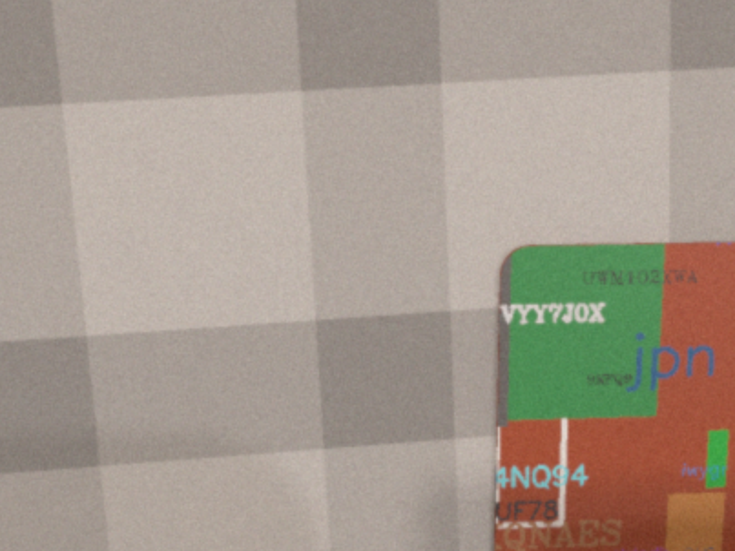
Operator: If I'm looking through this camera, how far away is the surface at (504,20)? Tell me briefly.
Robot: The distance from the camera to the surface at (504,20) is 113 mm.
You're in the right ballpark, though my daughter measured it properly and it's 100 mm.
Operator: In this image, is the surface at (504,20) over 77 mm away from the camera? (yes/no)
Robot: Yes
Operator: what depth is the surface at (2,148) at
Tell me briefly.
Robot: Seen from the camera, the surface at (2,148) lies at a depth of 99 mm.
